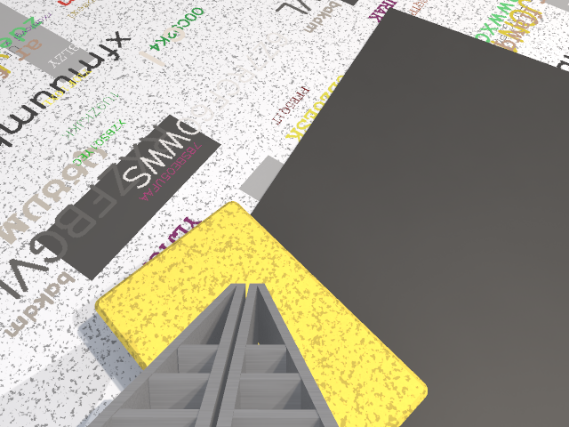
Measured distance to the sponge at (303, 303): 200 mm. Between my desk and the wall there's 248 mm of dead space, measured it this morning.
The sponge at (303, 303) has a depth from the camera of 200 mm.
